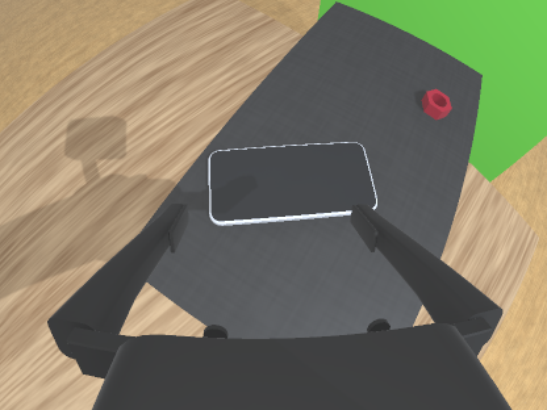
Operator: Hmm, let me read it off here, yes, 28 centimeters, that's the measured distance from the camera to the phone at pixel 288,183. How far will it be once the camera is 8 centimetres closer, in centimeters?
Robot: 20 centimetres
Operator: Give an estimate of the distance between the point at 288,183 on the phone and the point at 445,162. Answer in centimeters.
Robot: ~18.1 centimetres
